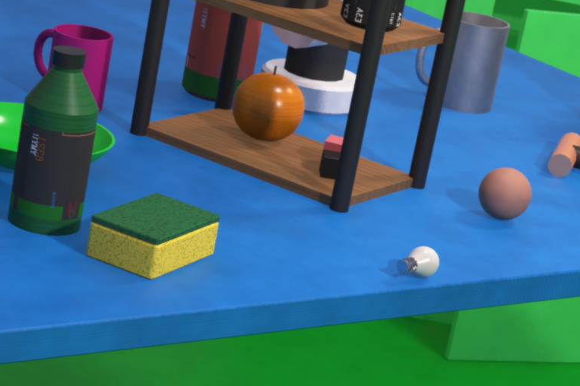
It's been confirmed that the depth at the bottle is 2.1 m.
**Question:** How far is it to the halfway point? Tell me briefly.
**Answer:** That would be 1.05 m.

